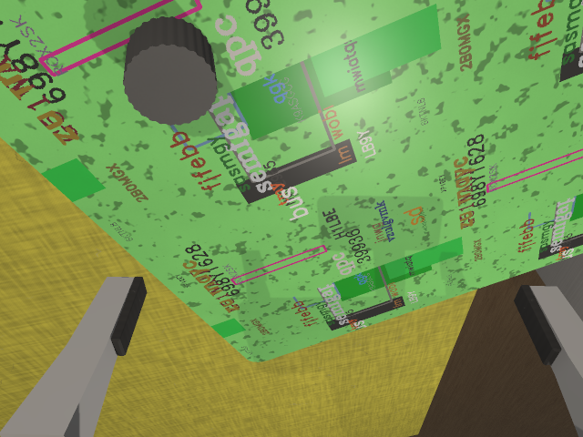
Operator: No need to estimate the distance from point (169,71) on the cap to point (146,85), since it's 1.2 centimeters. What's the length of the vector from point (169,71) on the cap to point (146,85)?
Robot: 1.2 centimeters.
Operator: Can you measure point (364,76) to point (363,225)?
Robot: 12 centimeters.
